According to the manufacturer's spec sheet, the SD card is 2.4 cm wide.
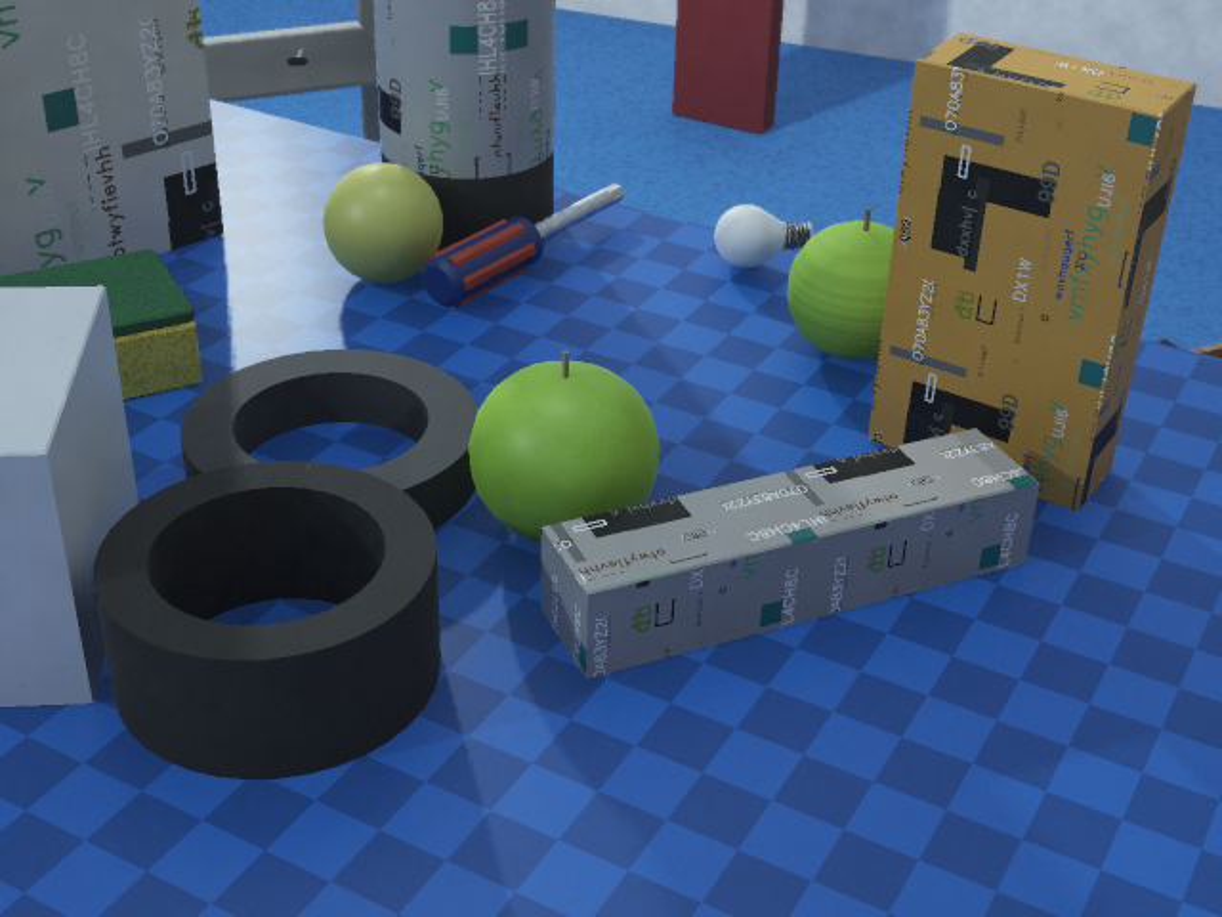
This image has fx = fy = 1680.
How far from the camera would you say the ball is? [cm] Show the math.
Physical size: about 5.5 cm
Opposite edges: (323, 222), (442, 222)
Size in the image = 442 - 323 = 119 px
Depth = focal length * physical size / size in the image = 1680 * 5.5 / 119 = 77.6 cm
